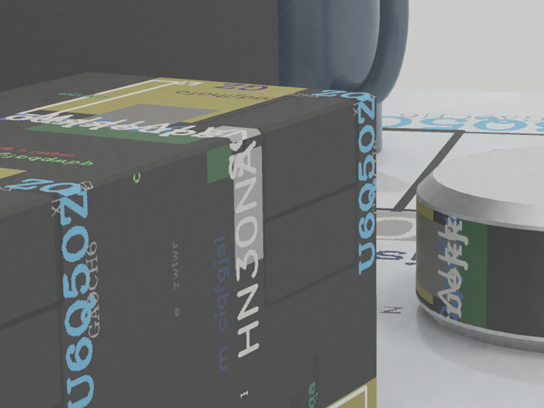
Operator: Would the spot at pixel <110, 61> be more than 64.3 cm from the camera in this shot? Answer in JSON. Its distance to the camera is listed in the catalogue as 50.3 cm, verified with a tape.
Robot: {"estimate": false}
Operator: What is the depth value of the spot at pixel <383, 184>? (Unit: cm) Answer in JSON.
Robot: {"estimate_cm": 62}
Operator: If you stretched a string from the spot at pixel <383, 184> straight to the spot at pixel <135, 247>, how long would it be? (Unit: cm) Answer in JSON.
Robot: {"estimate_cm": 33.7}
